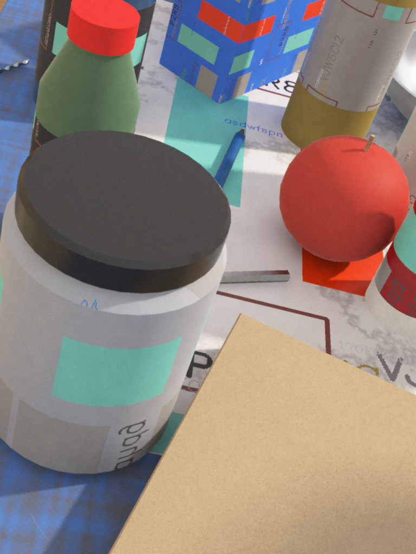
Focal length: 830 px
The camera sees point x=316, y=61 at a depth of 21.5 inches.
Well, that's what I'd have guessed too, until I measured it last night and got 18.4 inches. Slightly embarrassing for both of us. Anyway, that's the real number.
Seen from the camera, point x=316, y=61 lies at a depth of 18.4 inches.
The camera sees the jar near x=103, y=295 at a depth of 9.3 inches.
